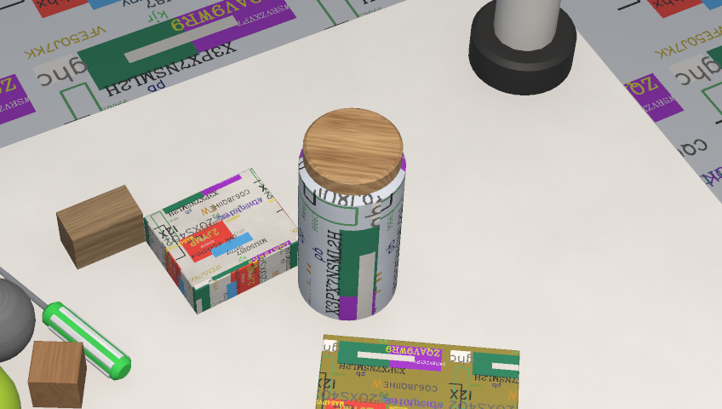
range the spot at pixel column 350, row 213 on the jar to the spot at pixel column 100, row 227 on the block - 0.201 metres.
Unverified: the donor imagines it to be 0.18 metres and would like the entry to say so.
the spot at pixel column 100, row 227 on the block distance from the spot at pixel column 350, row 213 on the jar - 0.201 metres.
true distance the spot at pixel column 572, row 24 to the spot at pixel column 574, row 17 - 1.16 metres.
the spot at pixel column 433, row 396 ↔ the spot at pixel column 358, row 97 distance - 0.322 metres.
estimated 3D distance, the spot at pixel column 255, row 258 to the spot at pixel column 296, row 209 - 0.077 metres.
